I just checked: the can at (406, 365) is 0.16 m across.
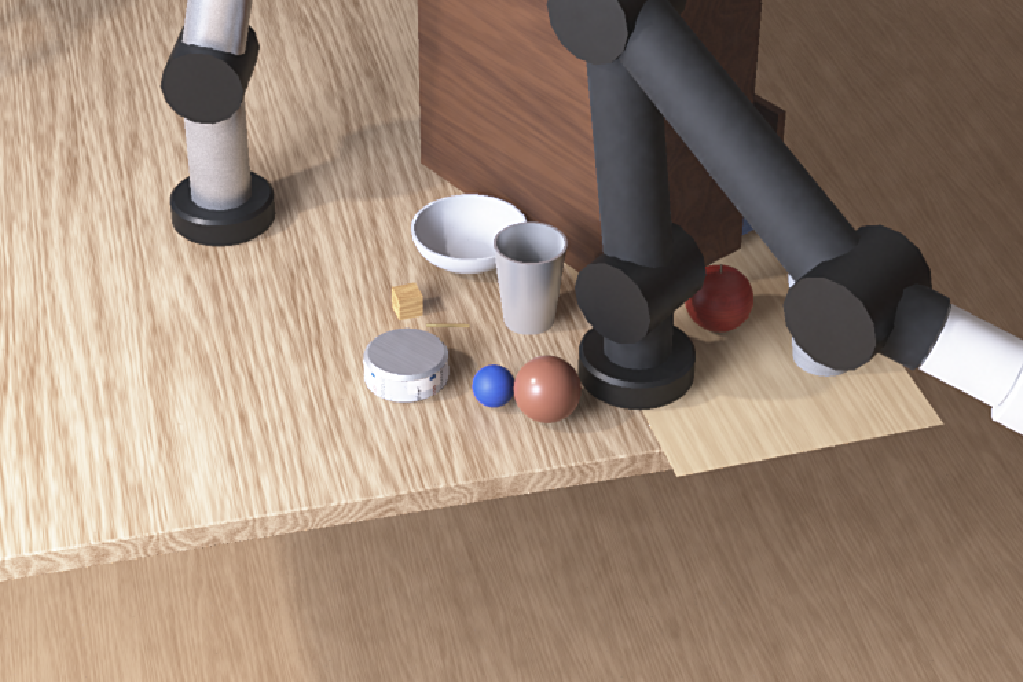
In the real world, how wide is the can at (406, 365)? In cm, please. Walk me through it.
Physical span = 16.0 cm (your figure)
Answer: 16.0 cm
